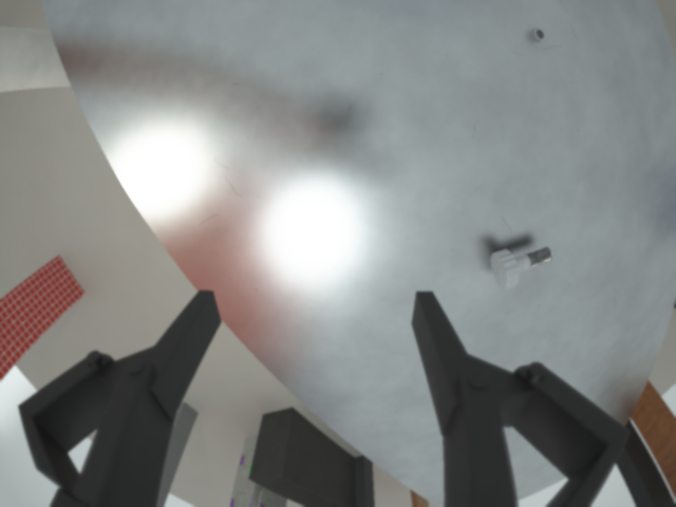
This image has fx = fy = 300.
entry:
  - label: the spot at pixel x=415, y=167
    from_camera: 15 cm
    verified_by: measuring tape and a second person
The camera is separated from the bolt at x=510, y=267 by 15.1 cm.
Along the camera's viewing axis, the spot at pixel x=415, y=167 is 15 cm out.
